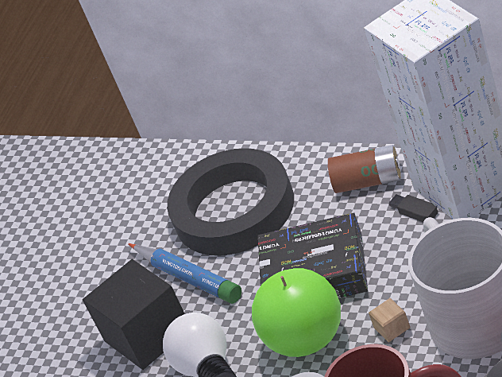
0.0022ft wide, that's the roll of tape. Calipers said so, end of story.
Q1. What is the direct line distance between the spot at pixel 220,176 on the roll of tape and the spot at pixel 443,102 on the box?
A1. Around 0.9ft.

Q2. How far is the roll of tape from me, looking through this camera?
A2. Looks like 5.4ft.

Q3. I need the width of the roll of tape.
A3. That 0.0022ft doesn't fit this picture. I'd estimate 0.4ft.

